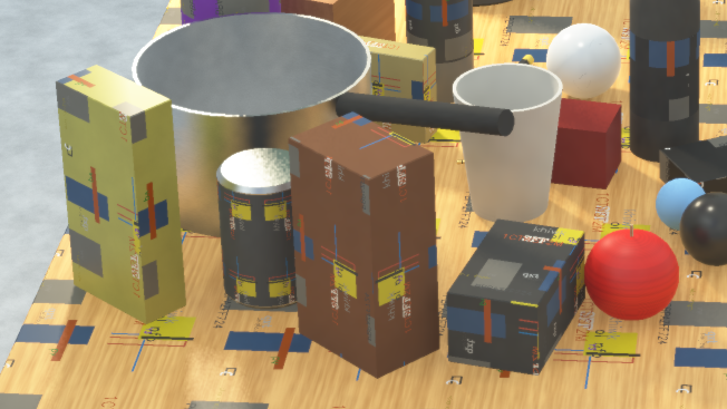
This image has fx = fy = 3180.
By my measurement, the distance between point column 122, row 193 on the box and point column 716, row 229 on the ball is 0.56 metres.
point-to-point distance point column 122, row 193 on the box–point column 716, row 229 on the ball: 0.56 metres
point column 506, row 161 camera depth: 3.09 metres
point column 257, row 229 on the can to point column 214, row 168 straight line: 0.15 metres
